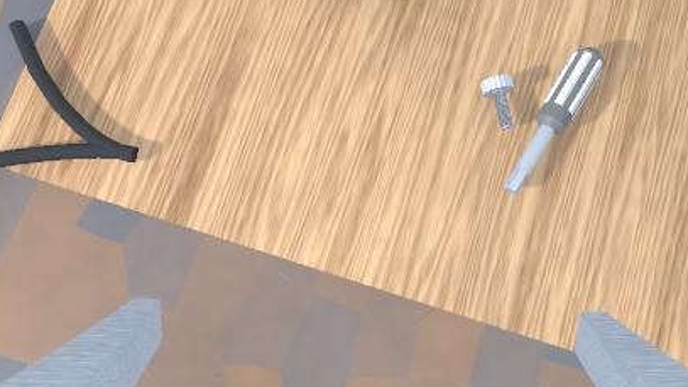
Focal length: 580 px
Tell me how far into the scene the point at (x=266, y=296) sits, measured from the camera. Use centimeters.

Approximately 25.6 centimeters.

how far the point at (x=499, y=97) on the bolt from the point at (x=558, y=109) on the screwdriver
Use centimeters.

Approximately 2.6 centimeters.

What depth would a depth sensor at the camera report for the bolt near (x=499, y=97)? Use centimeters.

Approximately 26.3 centimeters.

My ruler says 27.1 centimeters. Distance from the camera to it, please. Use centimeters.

27.1 centimeters.

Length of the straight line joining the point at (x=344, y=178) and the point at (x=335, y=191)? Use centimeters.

Approximately 0.8 centimeters.

